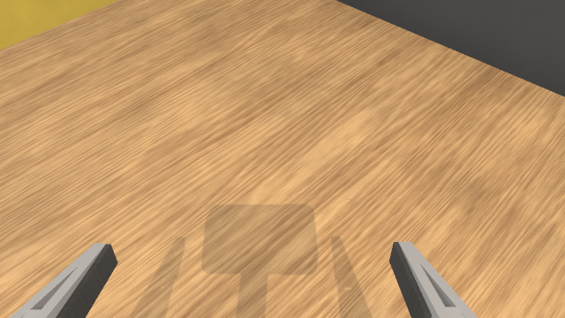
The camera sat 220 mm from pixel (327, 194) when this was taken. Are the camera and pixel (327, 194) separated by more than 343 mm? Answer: no
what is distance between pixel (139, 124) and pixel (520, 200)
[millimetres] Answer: 309 mm
